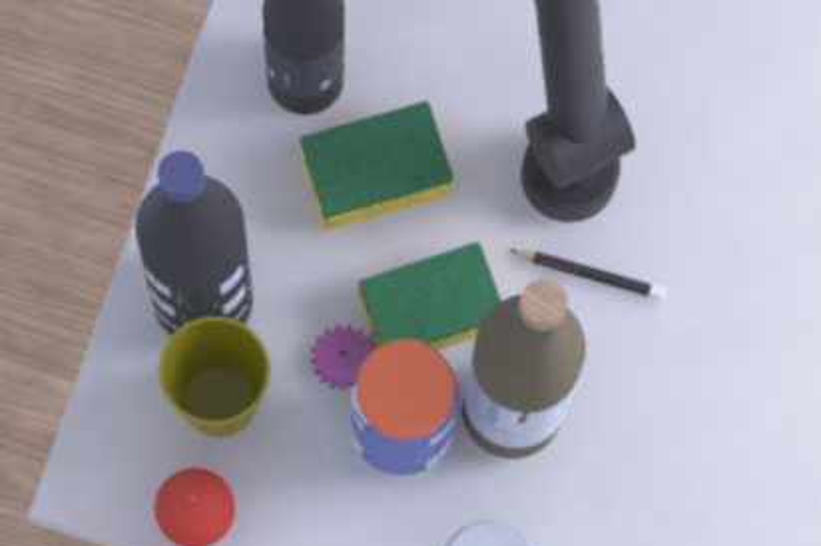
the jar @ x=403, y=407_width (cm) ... 7
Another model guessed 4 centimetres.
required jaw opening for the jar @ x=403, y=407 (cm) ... 7
